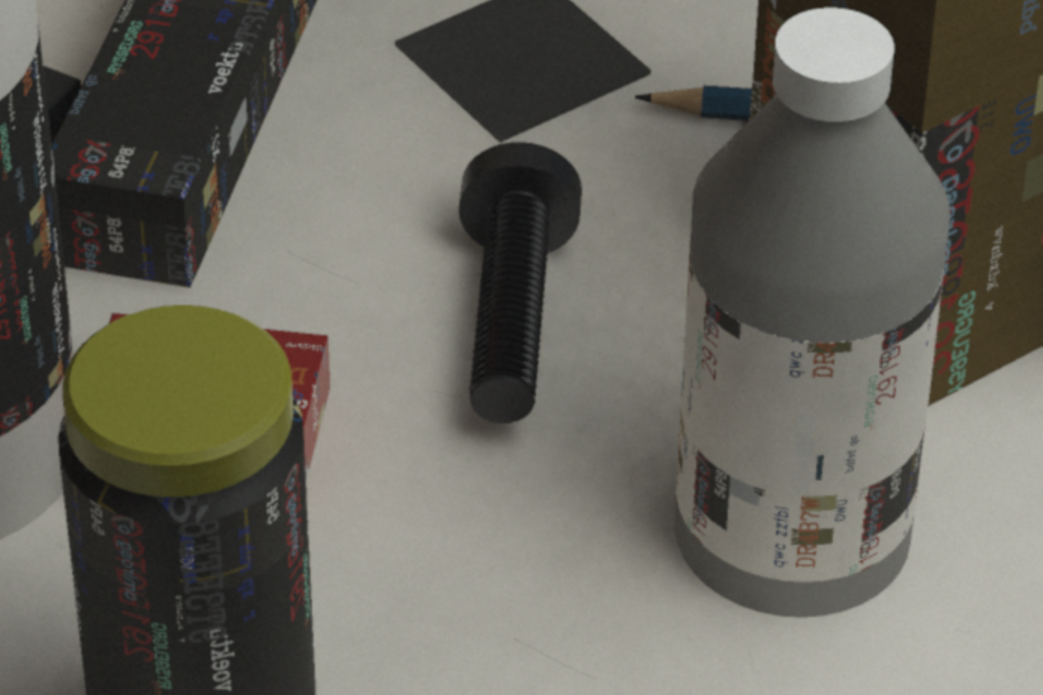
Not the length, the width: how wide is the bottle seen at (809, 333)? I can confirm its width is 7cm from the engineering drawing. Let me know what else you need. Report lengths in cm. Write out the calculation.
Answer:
True size ~ 7.0 cm (from the question)
No estimate is needed, so the answer is 7.0 cm.
